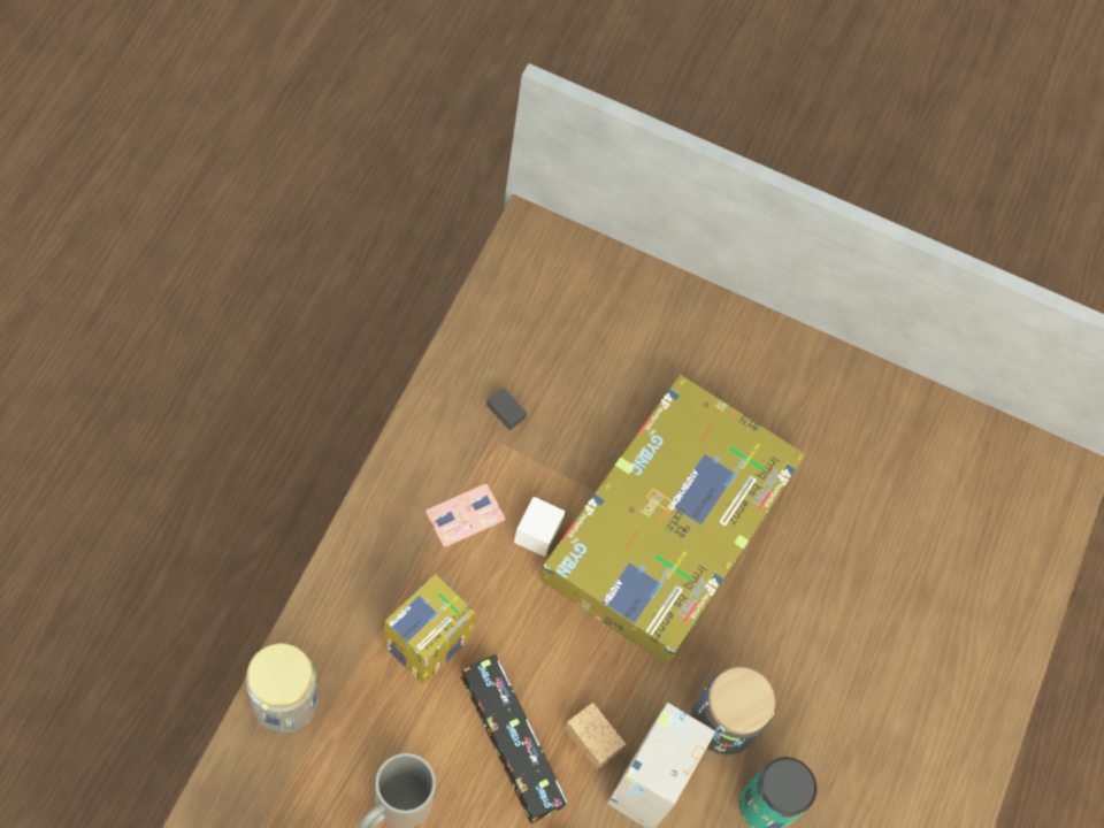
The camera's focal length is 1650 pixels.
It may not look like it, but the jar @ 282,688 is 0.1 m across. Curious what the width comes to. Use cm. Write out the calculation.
Actual size = 10.0 cm (your figure)
Answer: 10.0 cm
